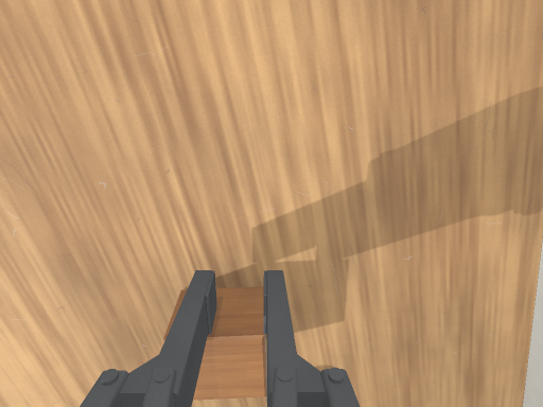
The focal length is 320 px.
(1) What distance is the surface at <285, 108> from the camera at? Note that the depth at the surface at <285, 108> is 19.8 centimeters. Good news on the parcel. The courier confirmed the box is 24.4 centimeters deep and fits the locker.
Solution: 19.8 centimeters
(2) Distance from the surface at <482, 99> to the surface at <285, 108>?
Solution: 12.2 centimeters
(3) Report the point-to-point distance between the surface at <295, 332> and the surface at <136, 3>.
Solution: 25.1 centimeters
